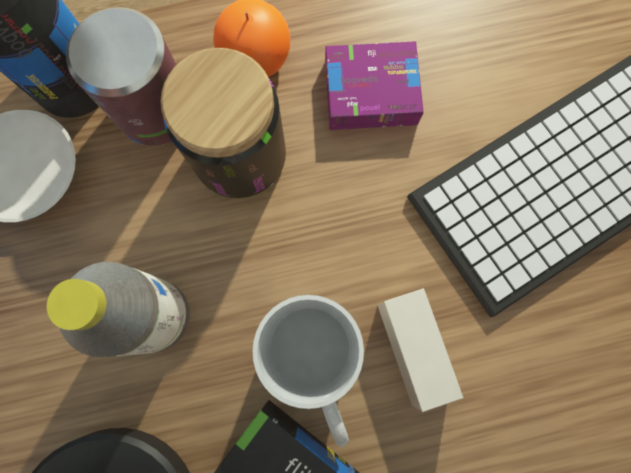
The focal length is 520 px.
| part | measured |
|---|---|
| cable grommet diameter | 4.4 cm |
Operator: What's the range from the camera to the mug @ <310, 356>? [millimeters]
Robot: The scene depth at the mug @ <310, 356> is 453 mm.
